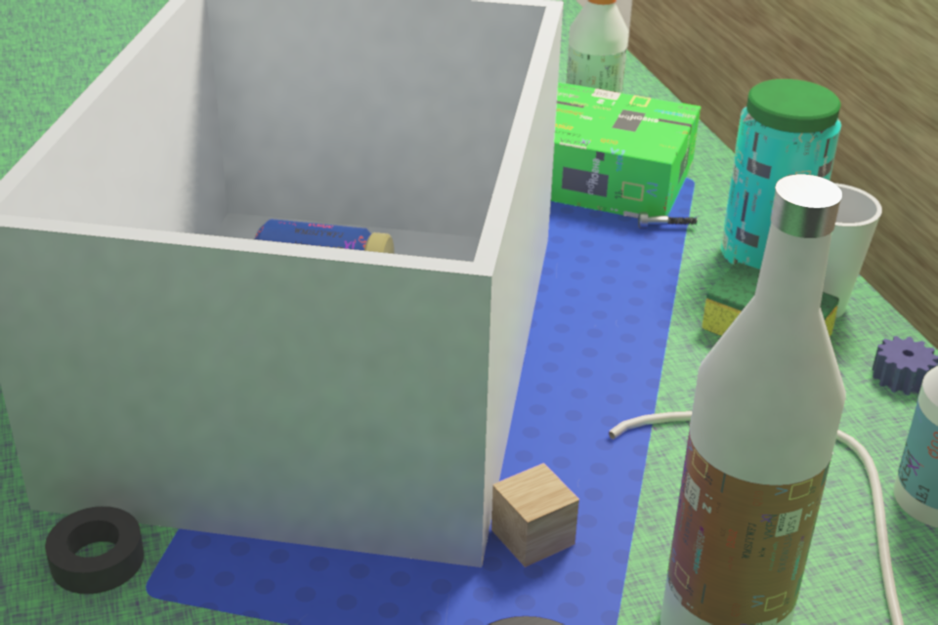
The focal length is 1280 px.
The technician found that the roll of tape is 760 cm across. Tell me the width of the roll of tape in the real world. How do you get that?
760 cm can't be right, so I'll go by the picture.
Distance ≈ 79.1 cm
Edge pixels: (48, 561), (142, 539)
Size in pixels = √((142 − 48)² + (561 − 539)²) = 97 px
Physical size = distance × size in pixels ÷ focal length = 79.1 × 97 ÷ 1280 = 6.0 cm
